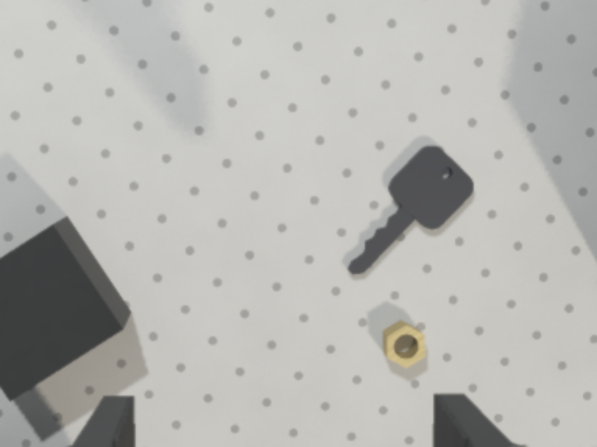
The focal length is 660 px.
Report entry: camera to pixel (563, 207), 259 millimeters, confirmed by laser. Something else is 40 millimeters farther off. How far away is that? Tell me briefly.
That comes to 299 millimeters.
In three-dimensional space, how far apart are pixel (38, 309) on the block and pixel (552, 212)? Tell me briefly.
It comes to 189 millimeters.
